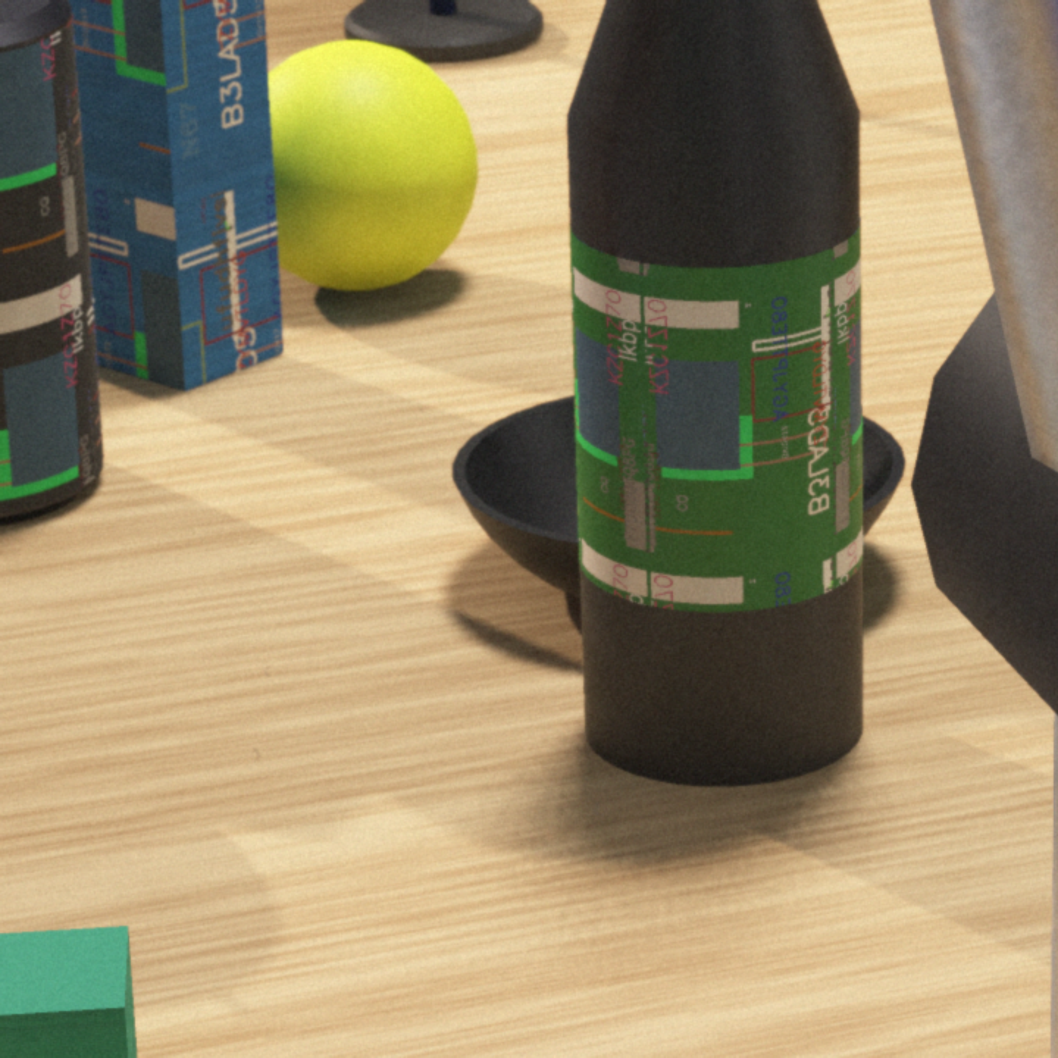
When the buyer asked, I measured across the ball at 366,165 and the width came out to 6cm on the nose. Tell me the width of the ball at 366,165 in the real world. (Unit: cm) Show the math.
Actual size = 6.0 cm, as given
So the width is 6.0 cm.
